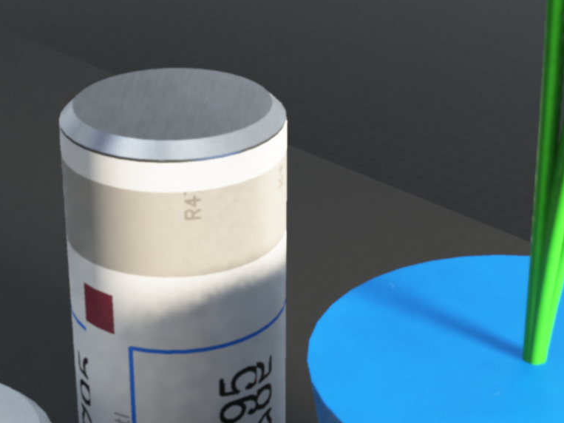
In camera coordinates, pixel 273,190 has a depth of 41.6 cm.
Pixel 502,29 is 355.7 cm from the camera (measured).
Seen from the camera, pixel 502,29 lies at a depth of 355.7 cm.
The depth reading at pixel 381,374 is 33.5 cm.
